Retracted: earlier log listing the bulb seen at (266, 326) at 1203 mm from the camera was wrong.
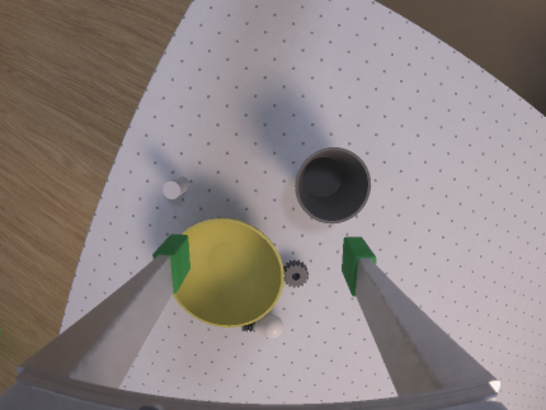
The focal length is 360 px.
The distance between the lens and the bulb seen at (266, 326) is 420 mm.
